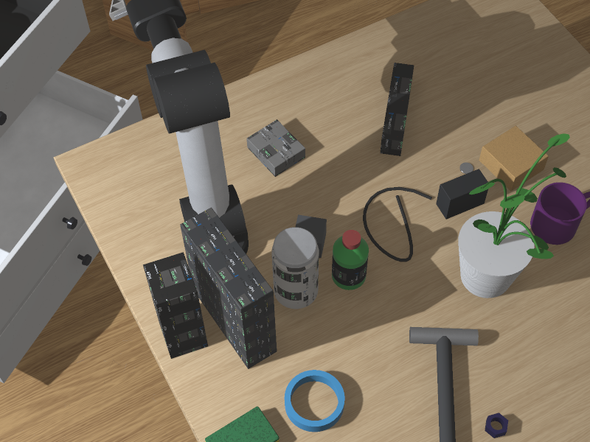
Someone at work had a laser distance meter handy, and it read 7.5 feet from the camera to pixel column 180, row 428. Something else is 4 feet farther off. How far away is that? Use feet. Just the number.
11.5

